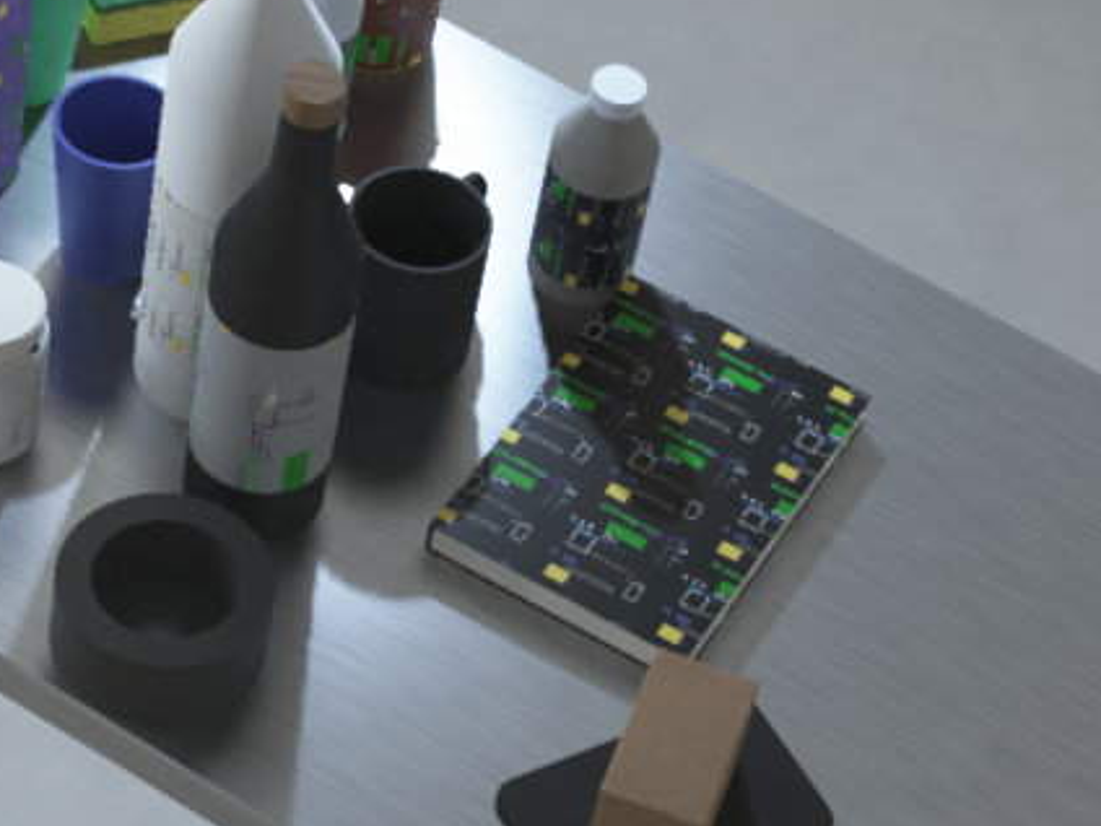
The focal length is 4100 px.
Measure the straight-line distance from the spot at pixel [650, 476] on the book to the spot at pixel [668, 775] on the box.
0.34 meters
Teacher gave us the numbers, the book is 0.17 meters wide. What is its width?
0.17 meters
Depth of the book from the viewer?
2.36 meters
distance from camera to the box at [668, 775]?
2.02 meters
